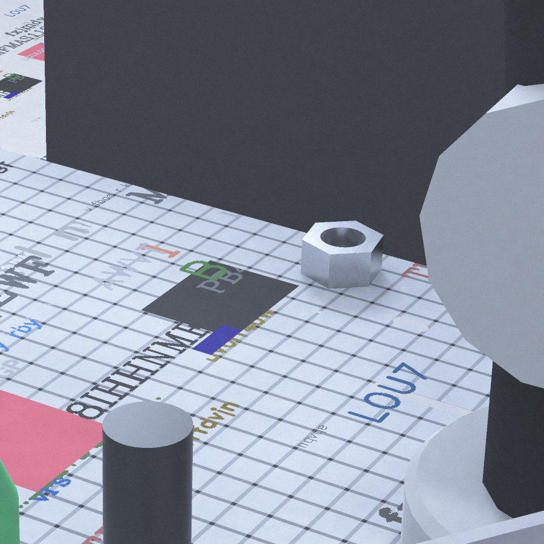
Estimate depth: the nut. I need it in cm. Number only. 95.6
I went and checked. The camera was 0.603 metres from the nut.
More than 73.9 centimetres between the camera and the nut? No.
